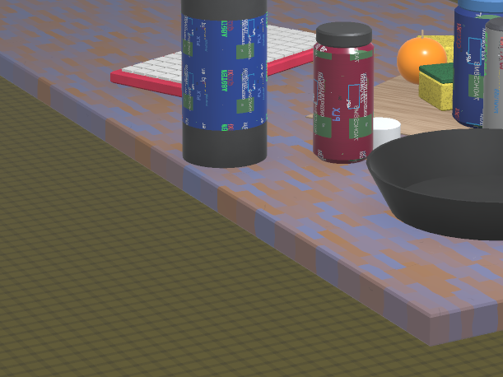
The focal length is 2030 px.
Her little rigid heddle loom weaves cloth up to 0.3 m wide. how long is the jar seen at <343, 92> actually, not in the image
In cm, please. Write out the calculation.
Distance ~ 208.6 cm
Endpoints: (342, 163), (344, 21)
Apparent span = sqrt((344 - 342)**2 + (163 - 21)**2) = 142 px
Actual span = distance * apparent span / focal length = 208.6 * 142 / 2030 = 14.6 cm
